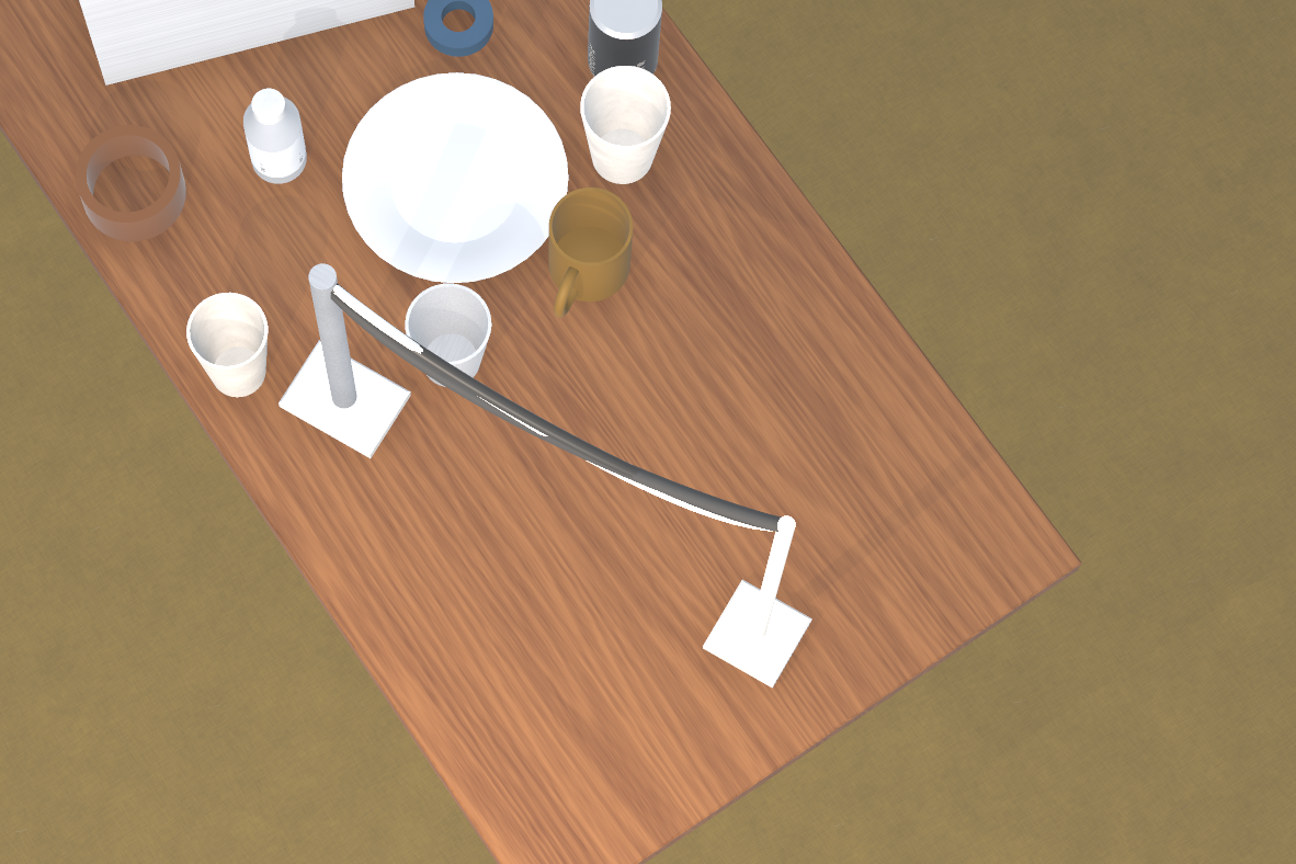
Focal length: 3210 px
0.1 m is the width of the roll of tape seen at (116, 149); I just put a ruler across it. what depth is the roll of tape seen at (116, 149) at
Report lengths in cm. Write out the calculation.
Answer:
Real size ≈ 10.0 cm (from the question)
Edge pixels: (81, 199), (180, 166)
Apparent size = √((180 - 81)² + (199 - 166)²) = 104 px
Distance from the camera = focal length · real size / apparent size = 3210 · 10.0 / 104 = 308.7 cm
